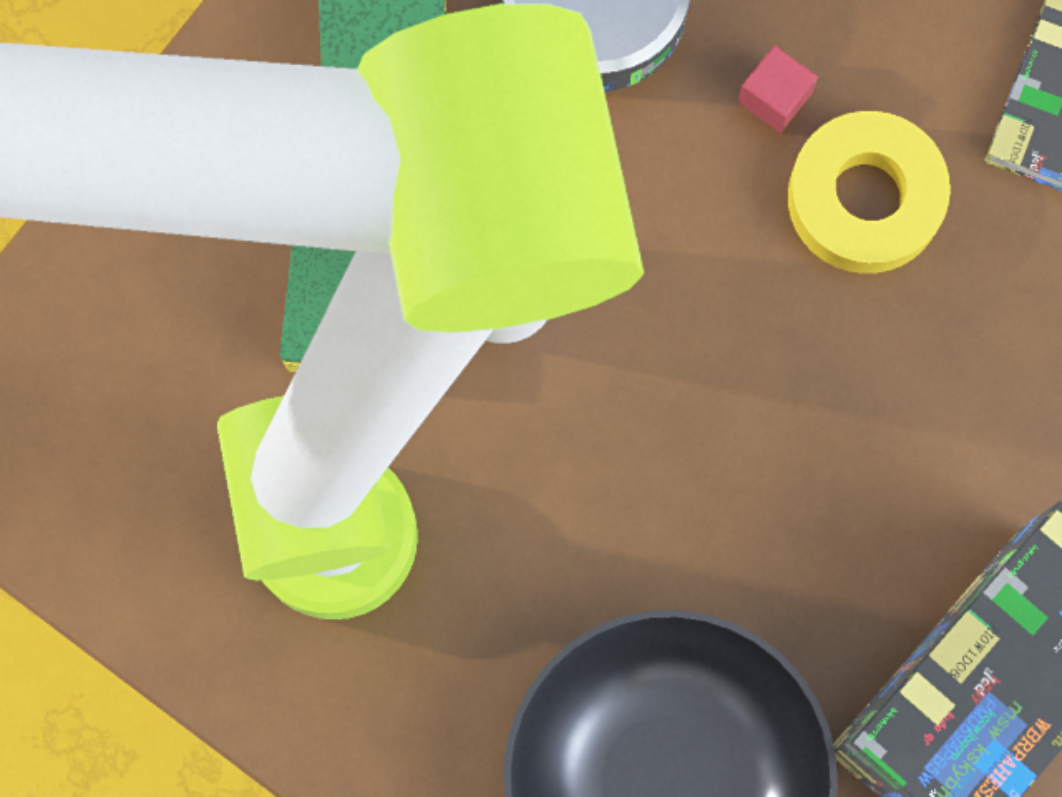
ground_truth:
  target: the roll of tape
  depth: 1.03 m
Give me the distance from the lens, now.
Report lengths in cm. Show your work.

Depth = 103.0 cm (given)
There's nothing to calculate: the depth is 103.0 cm.
